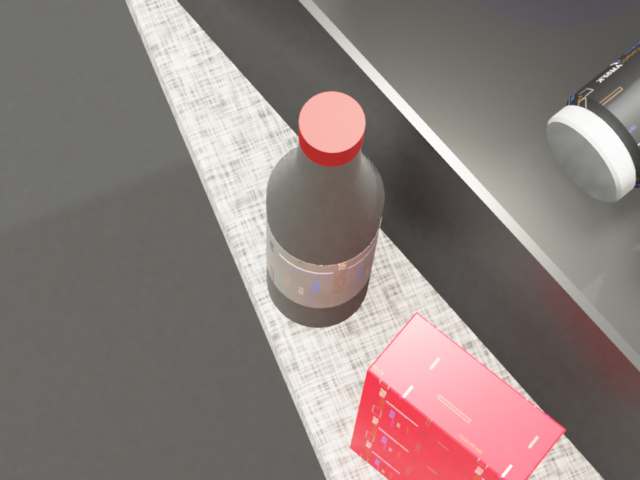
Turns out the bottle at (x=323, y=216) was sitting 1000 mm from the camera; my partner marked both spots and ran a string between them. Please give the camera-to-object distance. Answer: The depth is 1000 mm.
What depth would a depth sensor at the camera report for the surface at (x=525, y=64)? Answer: The depth is 1261 mm.
